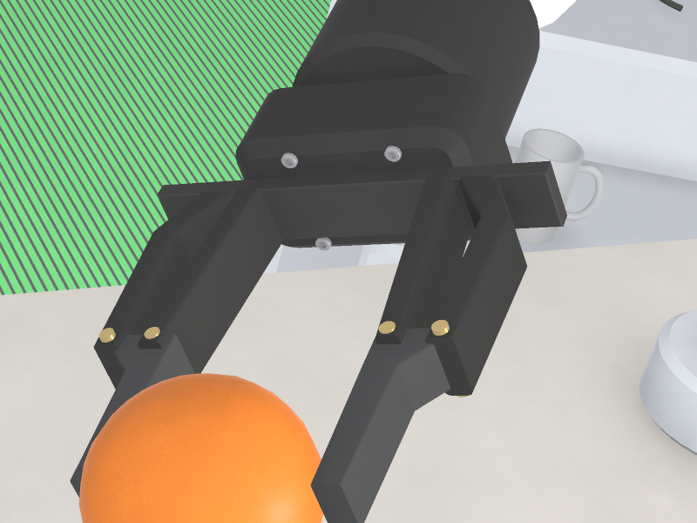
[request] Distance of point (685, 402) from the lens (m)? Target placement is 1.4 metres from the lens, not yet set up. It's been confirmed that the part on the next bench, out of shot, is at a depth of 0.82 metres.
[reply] about 0.822 m
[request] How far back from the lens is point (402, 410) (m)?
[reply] about 0.486 m
